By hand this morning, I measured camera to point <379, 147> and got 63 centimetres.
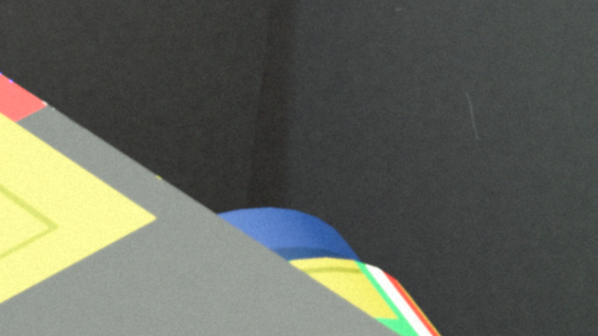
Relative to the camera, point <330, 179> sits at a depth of 64.9 centimetres.
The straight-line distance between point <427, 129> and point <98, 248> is 13.3 centimetres.
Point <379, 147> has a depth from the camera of 63 centimetres.
